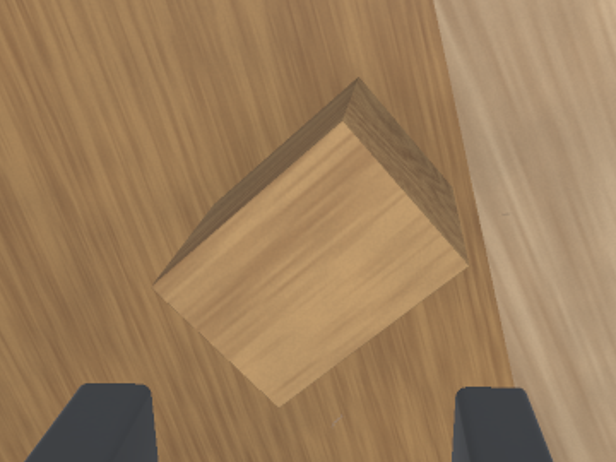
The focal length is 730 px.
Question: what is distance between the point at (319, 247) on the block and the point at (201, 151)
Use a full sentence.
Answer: Measured in 3D, the distance from the point at (319, 247) on the block to the point at (201, 151) is 8.3cm.

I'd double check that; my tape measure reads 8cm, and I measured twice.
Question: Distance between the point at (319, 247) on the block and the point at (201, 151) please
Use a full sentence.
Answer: A string stretched from the point at (319, 247) on the block to the point at (201, 151) would measure 8cm.

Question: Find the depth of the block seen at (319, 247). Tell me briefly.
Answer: The block seen at (319, 247) sits 17.6cm from the camera.

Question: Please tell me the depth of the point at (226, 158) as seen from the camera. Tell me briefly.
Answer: Measured from the camera, the point at (226, 158) is 24cm away.

